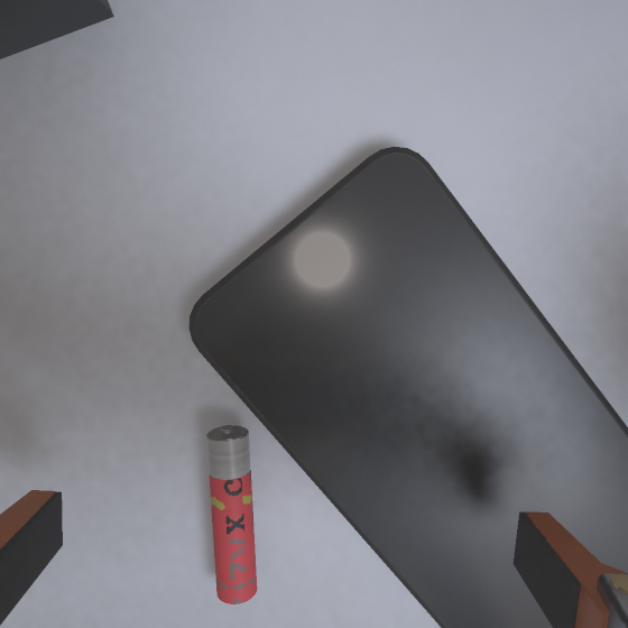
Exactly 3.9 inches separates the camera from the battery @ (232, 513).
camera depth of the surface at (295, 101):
3.8 inches
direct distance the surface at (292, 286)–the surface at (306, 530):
2 inches
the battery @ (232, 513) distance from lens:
3.9 inches
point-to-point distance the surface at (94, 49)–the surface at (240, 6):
1 inch
